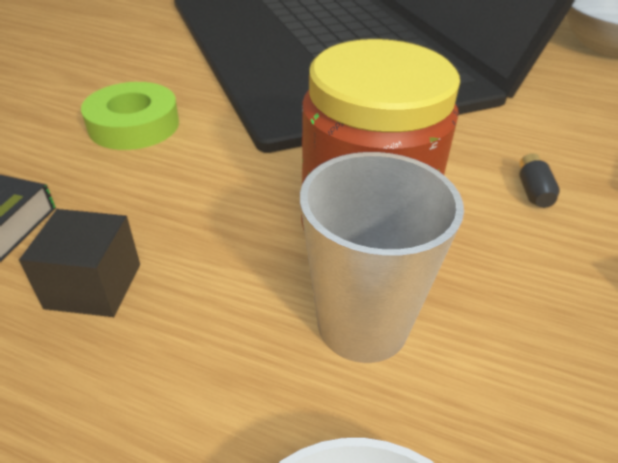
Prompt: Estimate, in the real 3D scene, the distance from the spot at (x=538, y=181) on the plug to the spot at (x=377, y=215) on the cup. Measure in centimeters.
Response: 13.8 cm.

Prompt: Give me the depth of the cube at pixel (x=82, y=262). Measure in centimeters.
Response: 24.6 cm.

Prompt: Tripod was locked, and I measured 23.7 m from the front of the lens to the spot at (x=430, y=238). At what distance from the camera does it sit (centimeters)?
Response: About 23.7 cm, going by the photo. Is 23.7 m a typo?

